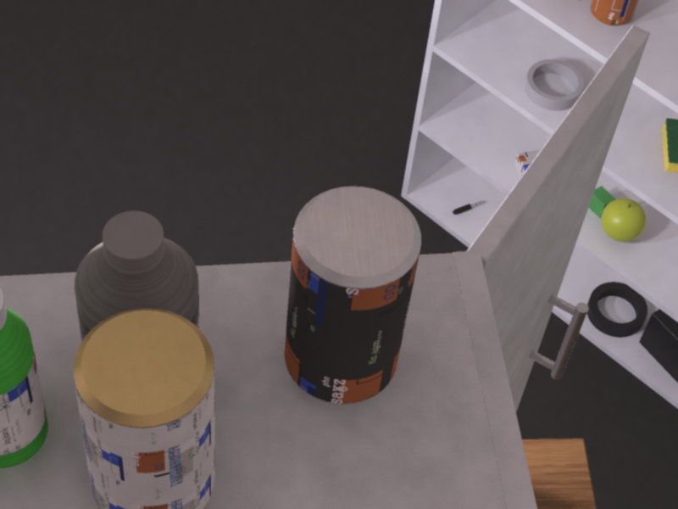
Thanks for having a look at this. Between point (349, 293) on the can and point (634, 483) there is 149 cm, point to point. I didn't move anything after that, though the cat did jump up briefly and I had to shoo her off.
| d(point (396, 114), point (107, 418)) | 189 cm |
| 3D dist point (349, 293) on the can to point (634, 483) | 149 cm |
